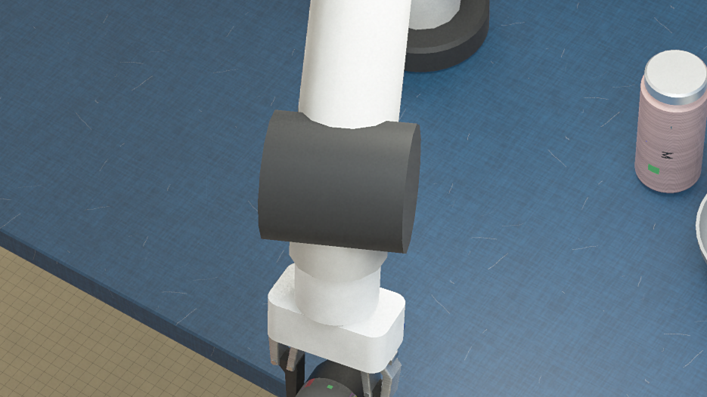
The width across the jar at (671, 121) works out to 0.06 m.
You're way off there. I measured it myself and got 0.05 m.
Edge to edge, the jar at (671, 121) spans 0.05 m.
